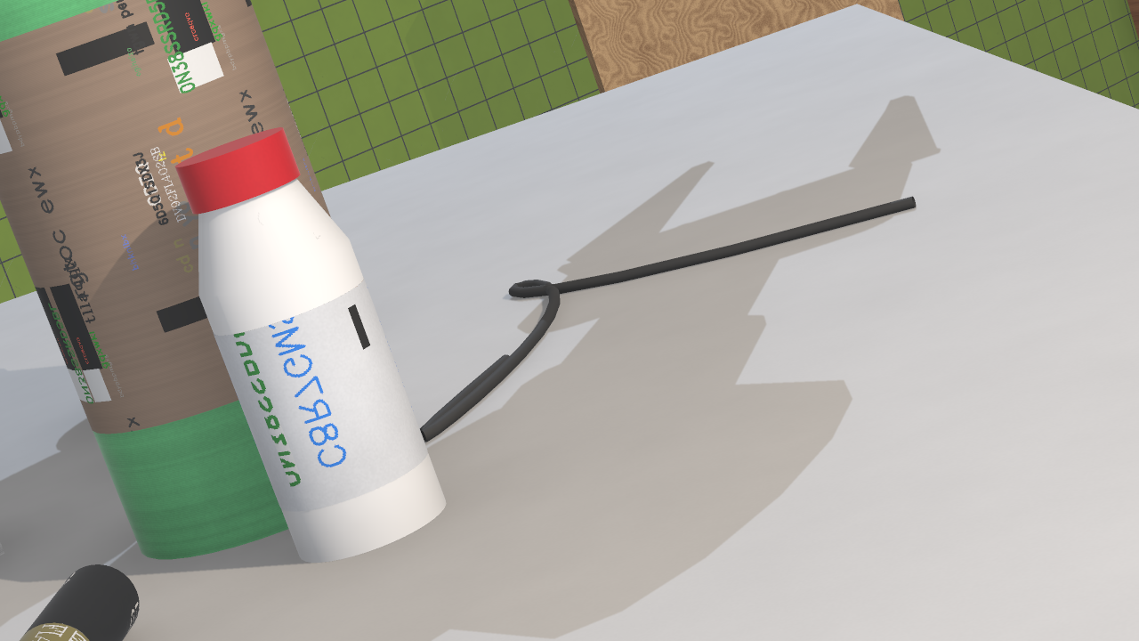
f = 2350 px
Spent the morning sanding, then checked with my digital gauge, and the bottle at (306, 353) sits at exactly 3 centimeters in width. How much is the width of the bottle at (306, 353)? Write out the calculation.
Physical span ~ 3.0 cm (your figure)
There's nothing to calculate: the width is 3.0 cm.
